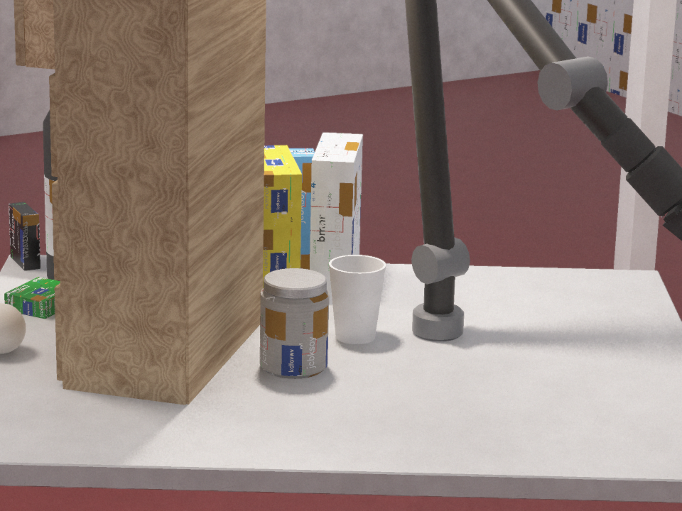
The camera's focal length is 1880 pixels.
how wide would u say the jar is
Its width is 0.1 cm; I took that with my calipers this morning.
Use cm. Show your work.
0.1 cm can't be right, so I'll go by the picture.
Distance from the camera ≈ 240.3 cm
Edges: (260, 323), (328, 324)
Span in the image = sqrt((328 - 260)^2 + (324 - 323)^2) = 68 px
Real span = distance from the camera * span in the image / focal length = 240.3 * 68 / 1880 = 8.7 cm
